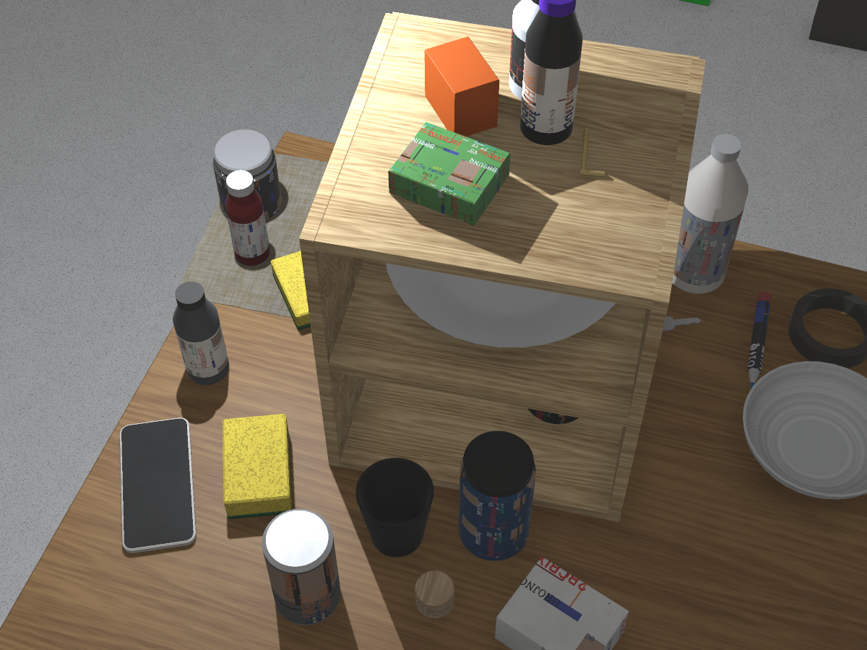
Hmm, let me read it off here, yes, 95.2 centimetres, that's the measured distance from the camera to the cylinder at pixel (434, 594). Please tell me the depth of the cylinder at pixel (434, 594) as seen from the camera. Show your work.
Distance: about 95.2 cm (your figure)
There's nothing to calculate: the depth is 95.2 cm.
